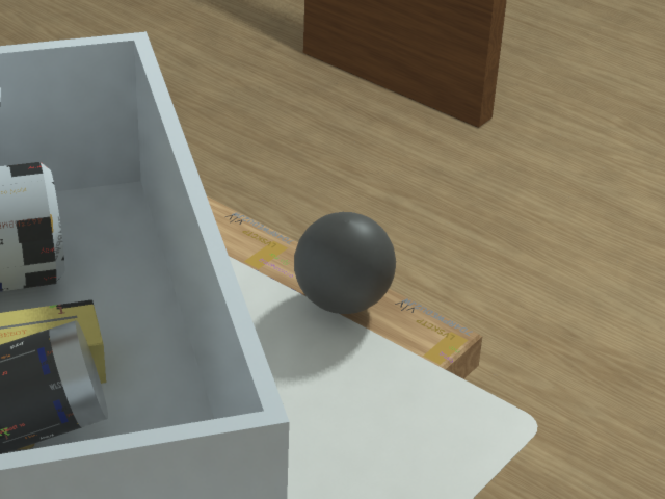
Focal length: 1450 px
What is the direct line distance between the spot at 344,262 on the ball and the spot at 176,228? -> They're about 10.9 centimeters apart.
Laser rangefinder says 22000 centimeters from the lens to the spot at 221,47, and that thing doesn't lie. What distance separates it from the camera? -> It looks closer to 275.2 centimeters, so I'd double-check that 22000 centimeters.
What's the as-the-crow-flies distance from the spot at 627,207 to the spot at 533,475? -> It's about 65.3 centimeters.
